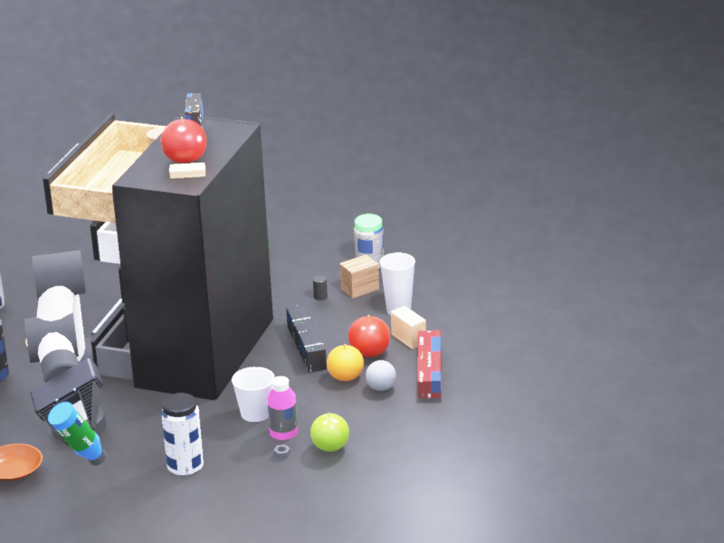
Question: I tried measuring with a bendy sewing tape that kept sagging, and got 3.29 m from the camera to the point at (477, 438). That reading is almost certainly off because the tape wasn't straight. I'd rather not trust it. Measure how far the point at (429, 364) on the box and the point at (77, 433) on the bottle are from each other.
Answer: 0.83 m

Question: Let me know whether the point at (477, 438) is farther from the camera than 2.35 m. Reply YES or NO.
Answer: YES

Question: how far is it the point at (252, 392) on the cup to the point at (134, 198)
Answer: 0.41 m

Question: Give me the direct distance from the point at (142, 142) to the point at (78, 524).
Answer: 0.82 m

